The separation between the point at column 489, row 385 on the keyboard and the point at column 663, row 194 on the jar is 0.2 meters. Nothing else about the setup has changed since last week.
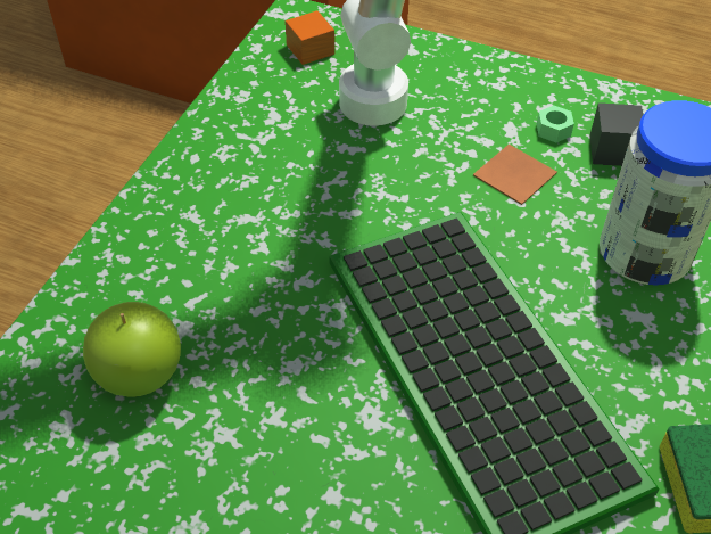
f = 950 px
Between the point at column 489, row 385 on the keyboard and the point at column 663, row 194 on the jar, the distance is 0.2 meters.
